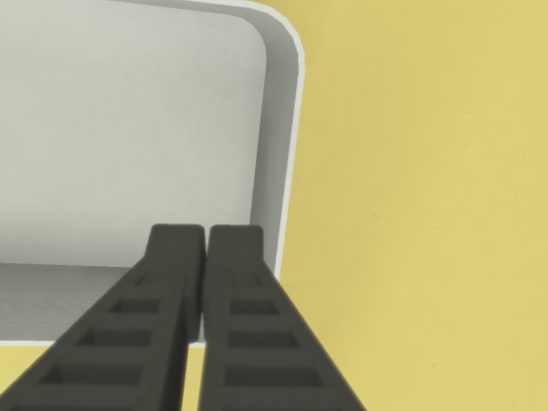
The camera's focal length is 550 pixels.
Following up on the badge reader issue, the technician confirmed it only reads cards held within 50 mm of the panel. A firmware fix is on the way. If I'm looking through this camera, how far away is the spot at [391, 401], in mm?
383 mm
